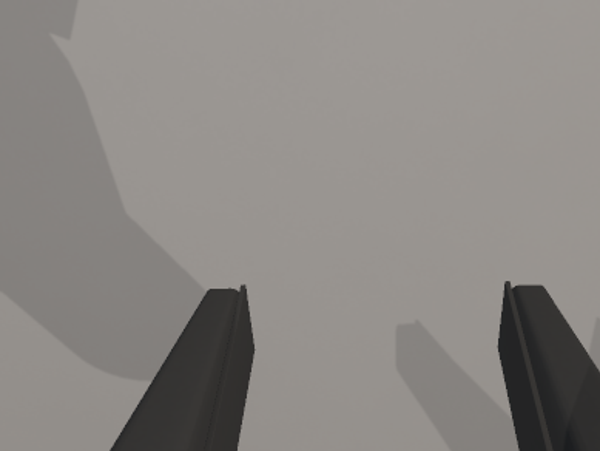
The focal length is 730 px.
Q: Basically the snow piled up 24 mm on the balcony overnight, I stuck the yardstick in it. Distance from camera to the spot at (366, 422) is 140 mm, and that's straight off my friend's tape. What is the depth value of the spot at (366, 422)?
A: 140 mm
